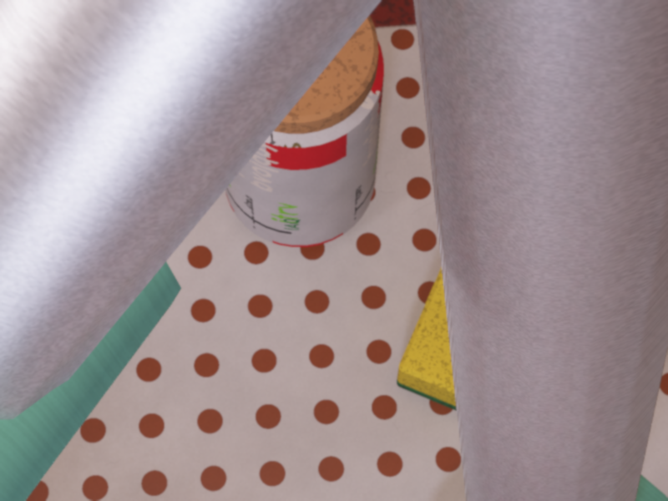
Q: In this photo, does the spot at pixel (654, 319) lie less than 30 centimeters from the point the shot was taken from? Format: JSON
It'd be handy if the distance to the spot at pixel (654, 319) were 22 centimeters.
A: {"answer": false}
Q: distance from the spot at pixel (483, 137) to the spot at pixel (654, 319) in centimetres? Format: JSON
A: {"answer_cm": 9.5}
